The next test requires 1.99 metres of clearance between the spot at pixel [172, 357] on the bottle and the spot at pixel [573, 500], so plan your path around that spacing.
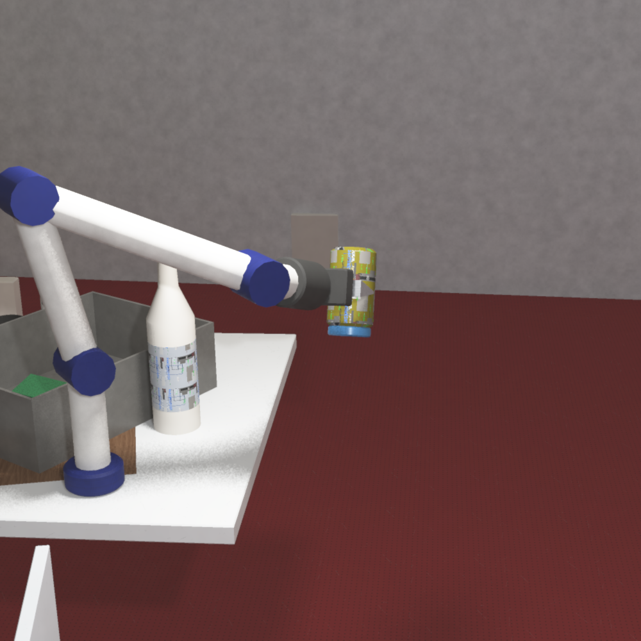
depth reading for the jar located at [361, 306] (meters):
1.89
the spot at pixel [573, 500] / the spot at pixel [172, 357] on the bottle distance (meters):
1.84
